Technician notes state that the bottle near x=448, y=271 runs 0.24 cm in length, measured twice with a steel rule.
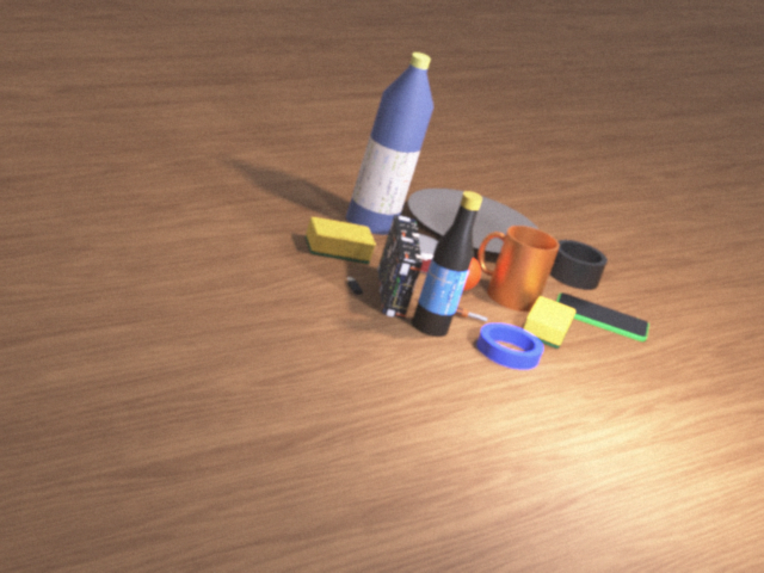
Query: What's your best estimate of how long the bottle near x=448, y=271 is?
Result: It looks closer to 0.24 meters, so I'd double-check that 0.24 cm.
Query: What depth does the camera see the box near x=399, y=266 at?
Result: 3.13 meters
